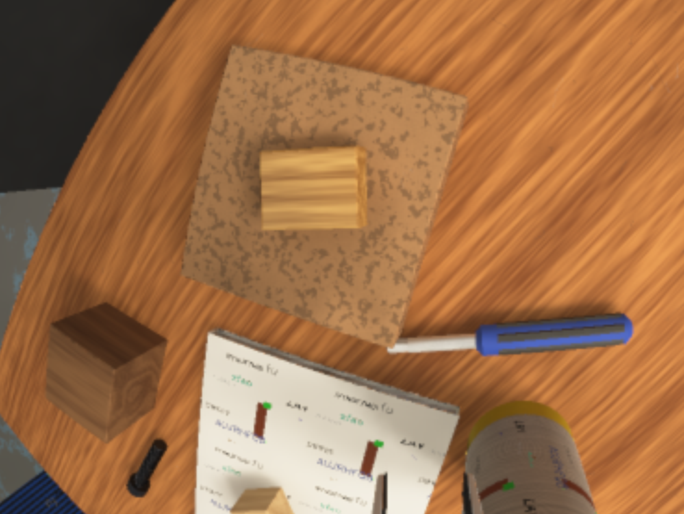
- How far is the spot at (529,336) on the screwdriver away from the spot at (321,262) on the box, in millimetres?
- roughly 96 mm
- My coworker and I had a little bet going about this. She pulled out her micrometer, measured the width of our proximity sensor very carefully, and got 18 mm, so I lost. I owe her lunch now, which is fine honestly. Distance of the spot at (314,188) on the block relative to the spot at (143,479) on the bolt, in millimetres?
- Roughly 230 mm in a straight line.
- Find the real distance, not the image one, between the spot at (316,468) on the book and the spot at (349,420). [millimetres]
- Estimated: 38 mm.
